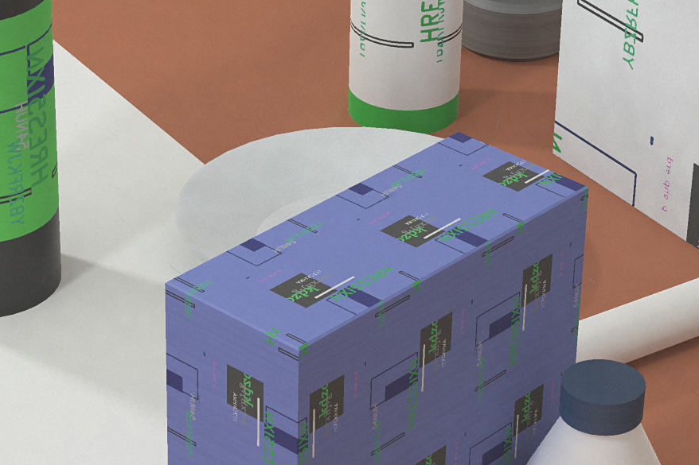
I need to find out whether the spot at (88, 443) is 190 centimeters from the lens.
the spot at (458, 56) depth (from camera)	140.8 centimeters
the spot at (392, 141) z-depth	136.5 centimeters
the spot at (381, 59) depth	139.1 centimeters
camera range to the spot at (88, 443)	115.8 centimeters
